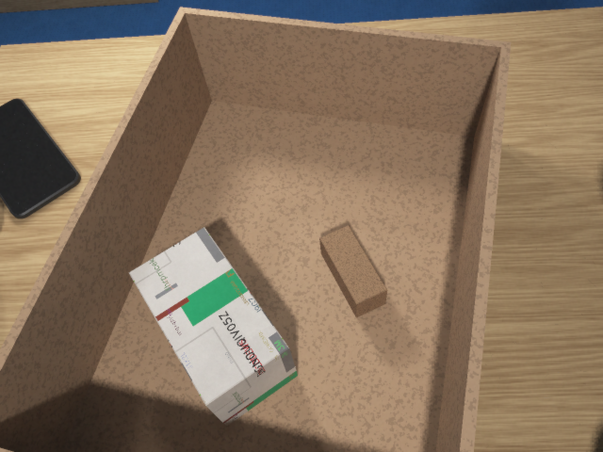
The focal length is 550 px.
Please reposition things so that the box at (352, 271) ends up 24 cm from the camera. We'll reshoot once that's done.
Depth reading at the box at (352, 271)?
roughly 46.1 cm
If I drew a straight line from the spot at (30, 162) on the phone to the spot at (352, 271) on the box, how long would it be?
roughly 36.7 cm
